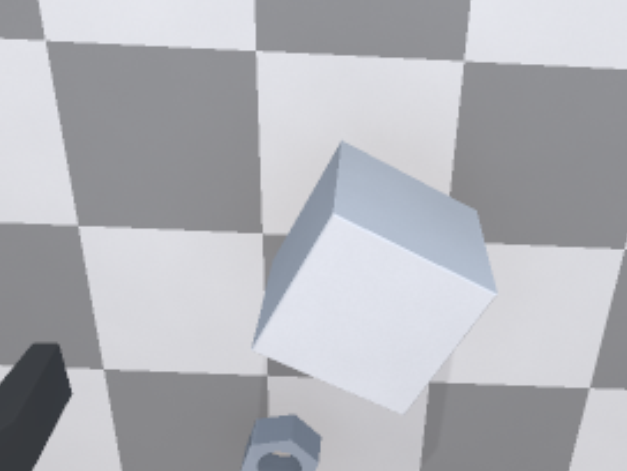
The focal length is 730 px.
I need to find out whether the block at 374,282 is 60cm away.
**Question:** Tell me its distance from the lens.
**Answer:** ~14cm

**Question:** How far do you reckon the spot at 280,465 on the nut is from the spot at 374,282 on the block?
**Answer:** ~9cm

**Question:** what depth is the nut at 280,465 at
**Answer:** ~21cm

